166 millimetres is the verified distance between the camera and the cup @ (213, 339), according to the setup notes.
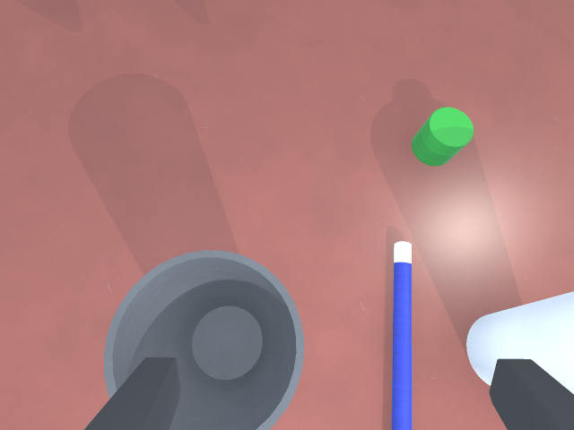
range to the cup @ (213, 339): 166 millimetres
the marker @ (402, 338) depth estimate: 168 millimetres
